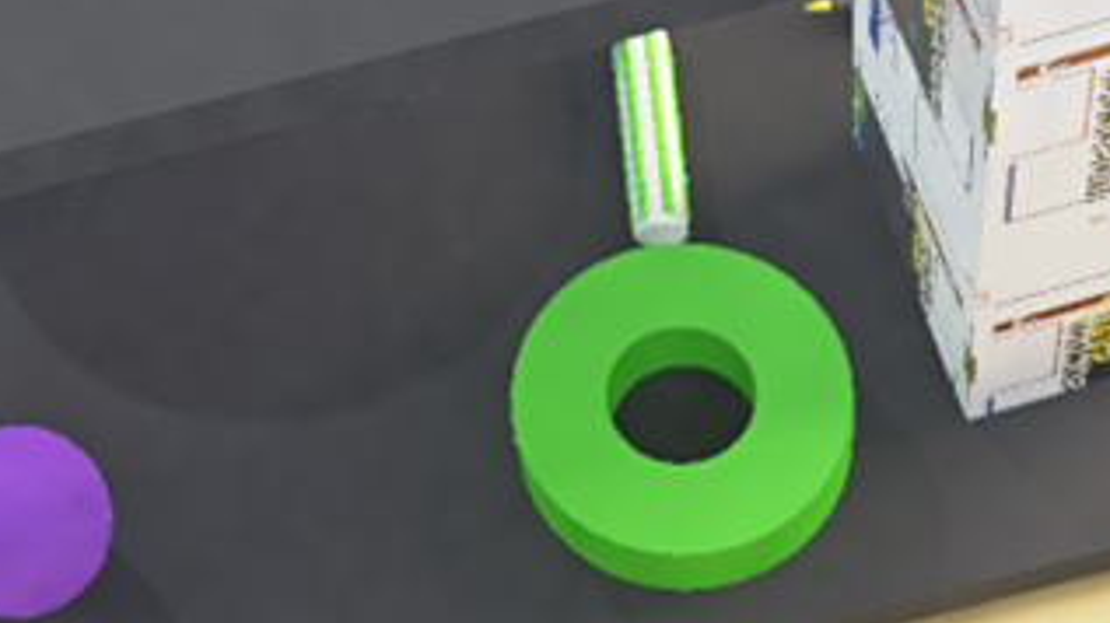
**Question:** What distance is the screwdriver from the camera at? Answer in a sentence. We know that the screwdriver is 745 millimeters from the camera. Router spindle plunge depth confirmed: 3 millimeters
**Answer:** It's 745 millimeters, as stated.

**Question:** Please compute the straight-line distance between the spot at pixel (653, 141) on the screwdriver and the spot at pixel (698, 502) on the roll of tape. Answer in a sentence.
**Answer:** It comes to 88 millimeters.

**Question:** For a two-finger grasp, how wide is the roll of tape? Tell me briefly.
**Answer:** 68 millimeters wide.

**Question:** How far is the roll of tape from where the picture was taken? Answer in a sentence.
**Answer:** The camera is 691 millimeters from the roll of tape.

